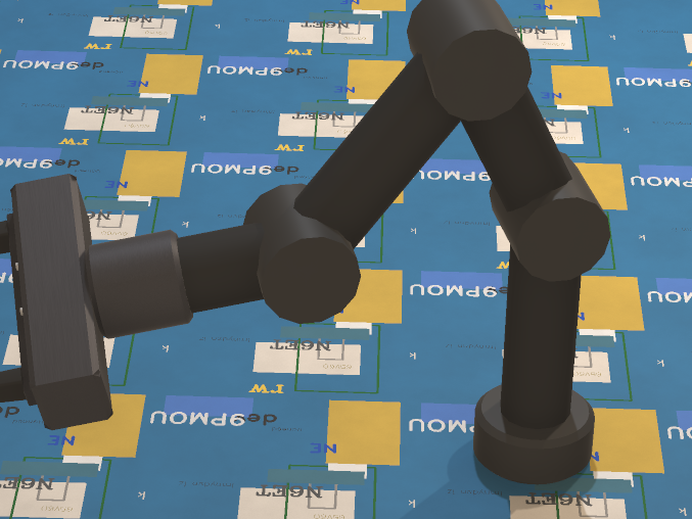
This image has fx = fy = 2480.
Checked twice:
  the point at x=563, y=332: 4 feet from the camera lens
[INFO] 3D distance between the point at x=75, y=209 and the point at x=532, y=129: 0.7 feet
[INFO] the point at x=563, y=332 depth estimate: 4 feet
